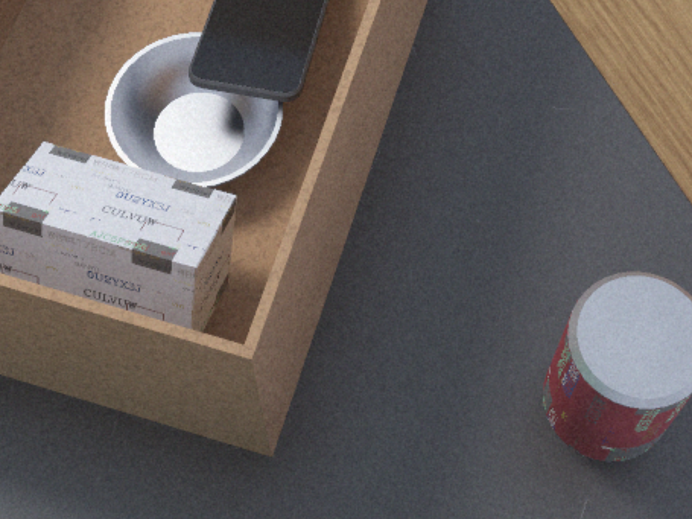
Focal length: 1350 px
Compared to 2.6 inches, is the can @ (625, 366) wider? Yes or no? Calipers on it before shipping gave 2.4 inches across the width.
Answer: No.
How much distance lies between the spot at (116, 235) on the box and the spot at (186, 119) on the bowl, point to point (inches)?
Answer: About 5 inches.
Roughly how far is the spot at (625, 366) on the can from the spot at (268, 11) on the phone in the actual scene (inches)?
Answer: About 11.3 inches.
